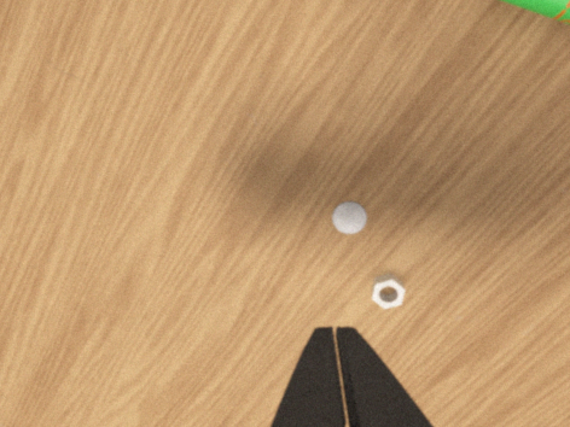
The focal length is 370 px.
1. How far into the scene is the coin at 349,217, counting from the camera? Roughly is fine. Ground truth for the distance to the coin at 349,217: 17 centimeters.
17 centimeters
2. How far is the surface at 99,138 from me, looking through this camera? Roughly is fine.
18 centimeters
